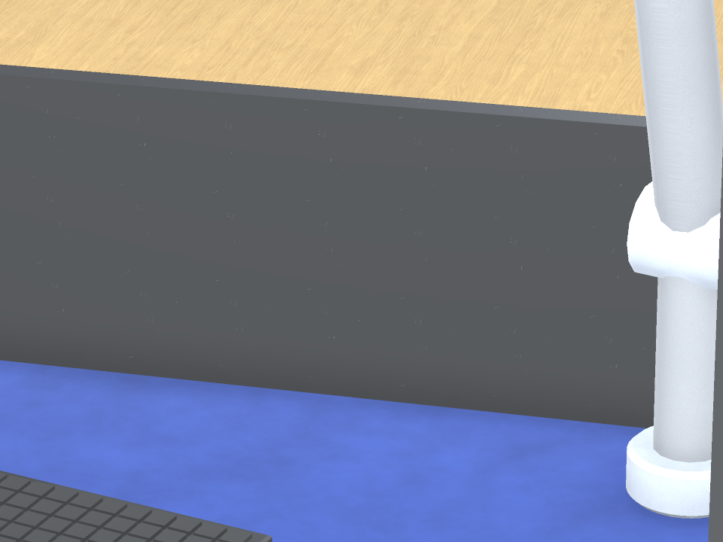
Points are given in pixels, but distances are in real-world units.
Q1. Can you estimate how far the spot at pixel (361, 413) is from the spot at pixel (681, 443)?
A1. 0.26 metres

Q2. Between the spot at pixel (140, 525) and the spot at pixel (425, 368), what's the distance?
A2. 0.28 metres

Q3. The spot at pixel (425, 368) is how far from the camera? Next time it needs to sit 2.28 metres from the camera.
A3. 2.24 metres

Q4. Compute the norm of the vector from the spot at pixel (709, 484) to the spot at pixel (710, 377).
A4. 0.07 metres

